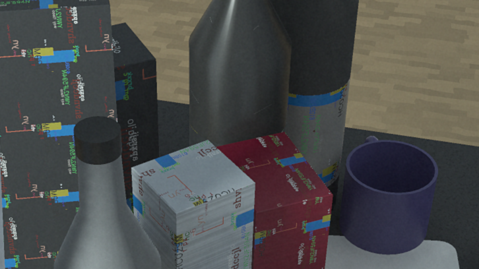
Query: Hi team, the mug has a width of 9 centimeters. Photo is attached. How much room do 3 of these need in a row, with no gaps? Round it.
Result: 27 centimeters
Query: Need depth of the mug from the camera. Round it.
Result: 102 centimeters
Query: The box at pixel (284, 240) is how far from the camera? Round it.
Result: 87 centimeters
